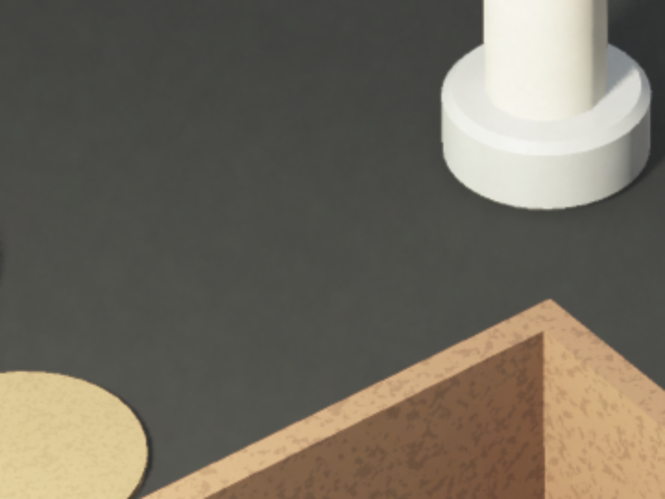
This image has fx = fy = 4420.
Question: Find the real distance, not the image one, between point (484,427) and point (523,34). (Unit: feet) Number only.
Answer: 0.8

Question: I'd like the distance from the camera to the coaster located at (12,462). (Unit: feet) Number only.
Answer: 5.5

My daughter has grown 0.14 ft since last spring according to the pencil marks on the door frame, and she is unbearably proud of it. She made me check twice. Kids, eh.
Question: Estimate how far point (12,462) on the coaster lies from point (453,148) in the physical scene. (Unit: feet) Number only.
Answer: 0.8

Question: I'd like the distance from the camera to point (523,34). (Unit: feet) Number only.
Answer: 5.8

